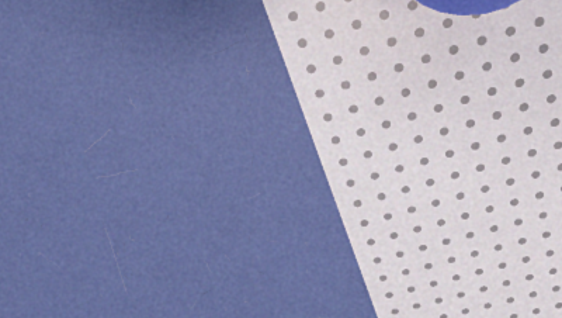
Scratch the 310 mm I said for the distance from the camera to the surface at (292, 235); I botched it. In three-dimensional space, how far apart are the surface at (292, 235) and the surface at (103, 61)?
109 mm
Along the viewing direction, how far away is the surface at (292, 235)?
266 mm
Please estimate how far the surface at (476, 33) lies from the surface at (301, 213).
102 mm
